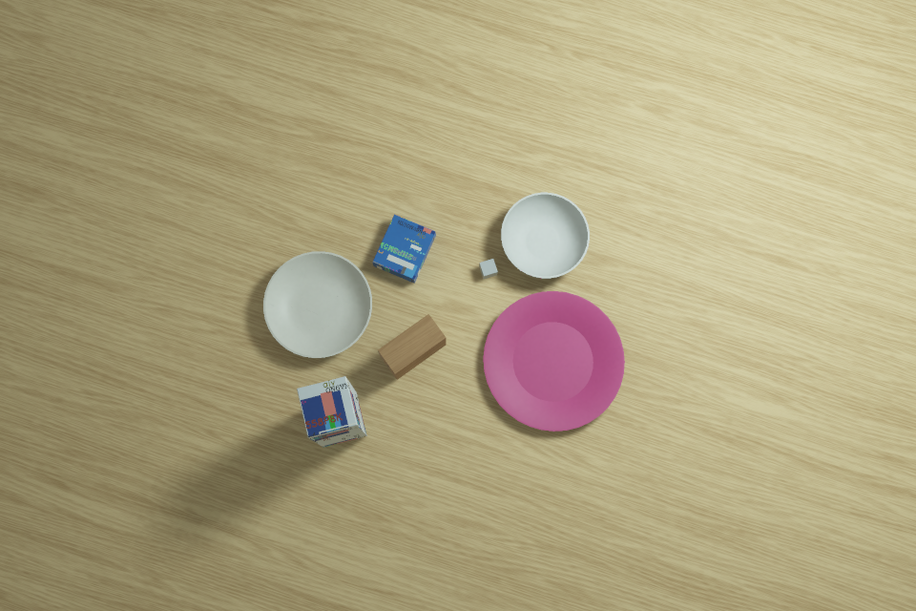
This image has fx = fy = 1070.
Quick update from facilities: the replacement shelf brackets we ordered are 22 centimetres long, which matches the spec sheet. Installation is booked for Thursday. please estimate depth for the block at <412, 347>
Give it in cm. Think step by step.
Real size ≈ 5.5 cm
Edge pixels: (402, 332), (423, 361)
Size in the image = sqrt((423 - 402)^2 + (361 - 332)^2) = 36 px
Depth = focal length * real size / size in the image = 1070 * 5.5 / 36 = 163.5 cm
